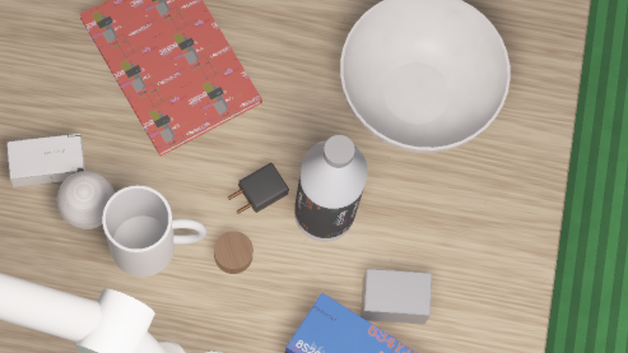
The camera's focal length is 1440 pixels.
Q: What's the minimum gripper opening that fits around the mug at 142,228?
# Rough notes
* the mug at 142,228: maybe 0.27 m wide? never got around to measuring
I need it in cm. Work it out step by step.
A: Distance ≈ 153.9 cm
Endpoints: (111, 252), (169, 208)
Size in pixels = √((169 - 111)² + (252 - 208)²) = 73 px
True size = distance · size in pixels / focal length = 153.9 · 73 / 1440 = 7.8 cm
